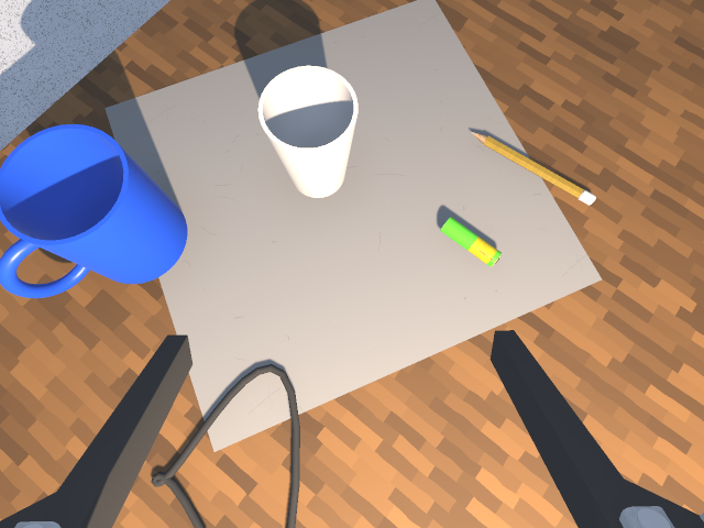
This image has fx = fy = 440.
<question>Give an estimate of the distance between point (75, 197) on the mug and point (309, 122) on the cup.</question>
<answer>~18.6 centimeters</answer>
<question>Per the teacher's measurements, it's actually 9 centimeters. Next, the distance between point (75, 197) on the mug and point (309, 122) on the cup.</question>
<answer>9 centimeters</answer>
